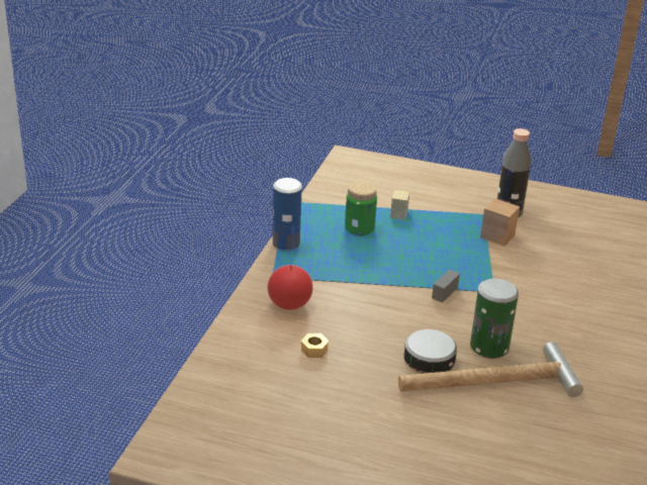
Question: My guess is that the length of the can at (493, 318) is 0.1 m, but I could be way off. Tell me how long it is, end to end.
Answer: 0.13 m

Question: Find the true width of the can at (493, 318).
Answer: 0.06 m

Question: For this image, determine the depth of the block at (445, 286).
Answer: 1.87 m

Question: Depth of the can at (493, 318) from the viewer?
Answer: 1.71 m

